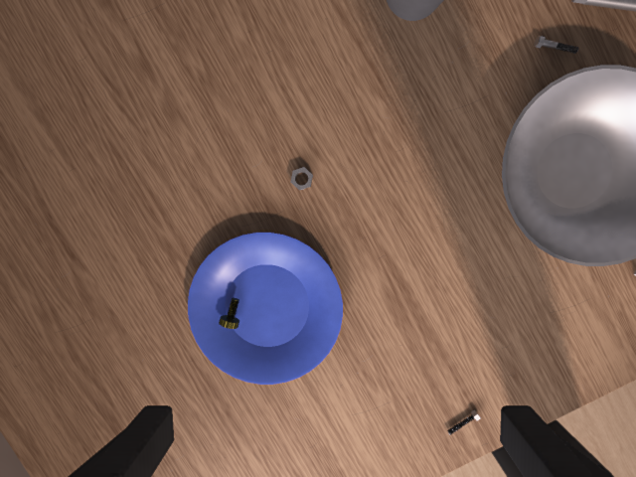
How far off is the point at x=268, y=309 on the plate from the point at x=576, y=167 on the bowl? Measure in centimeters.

Around 32.5 centimeters.

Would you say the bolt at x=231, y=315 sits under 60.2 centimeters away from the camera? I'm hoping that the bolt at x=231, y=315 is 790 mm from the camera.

Yes.

